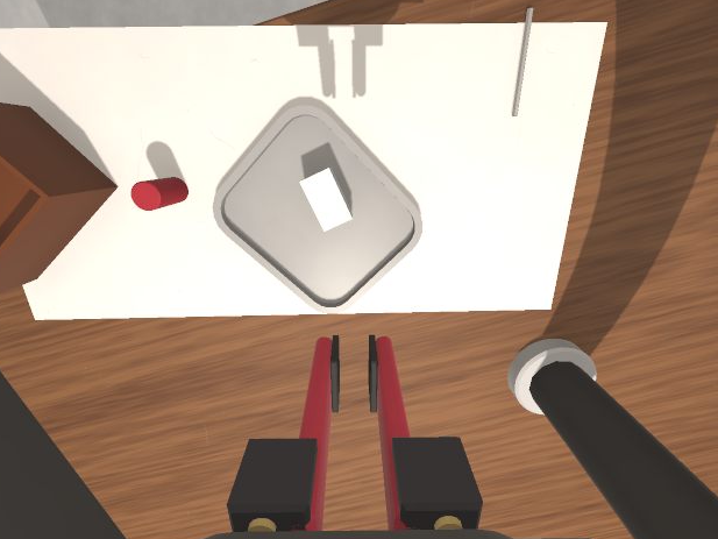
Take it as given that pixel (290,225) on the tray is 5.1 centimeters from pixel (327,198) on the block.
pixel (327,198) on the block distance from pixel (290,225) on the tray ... 5.1 centimeters
